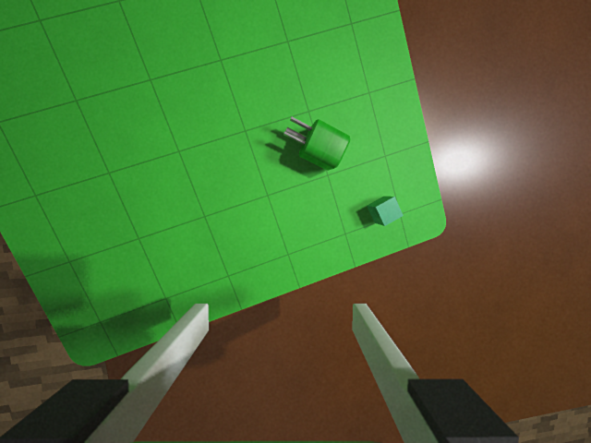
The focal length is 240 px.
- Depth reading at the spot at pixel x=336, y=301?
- 244mm
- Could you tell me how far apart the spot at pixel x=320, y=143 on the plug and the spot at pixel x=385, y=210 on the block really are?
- 84mm
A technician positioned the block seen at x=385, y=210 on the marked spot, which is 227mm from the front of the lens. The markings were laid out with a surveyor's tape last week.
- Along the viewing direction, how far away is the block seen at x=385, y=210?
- 227mm
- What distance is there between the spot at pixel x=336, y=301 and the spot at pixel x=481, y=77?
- 278mm
